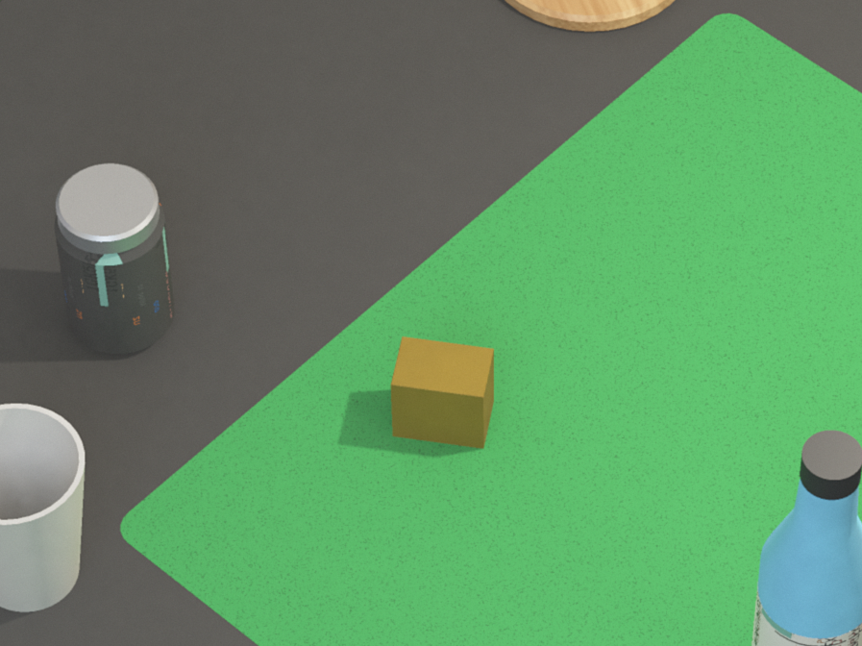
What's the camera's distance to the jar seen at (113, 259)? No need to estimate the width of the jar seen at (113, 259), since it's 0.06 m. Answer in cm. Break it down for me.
Physical size ≈ 6.0 cm, as given
Edge pixels: (59, 264), (167, 252)
Size in pixels = √((167 - 59)² + (264 - 252)²) = 109 px
Focal length ≈ 3660 px
Depth = focal length × physical size / size in pixels = 3660 × 6.0 / 109 = 201.5 cm
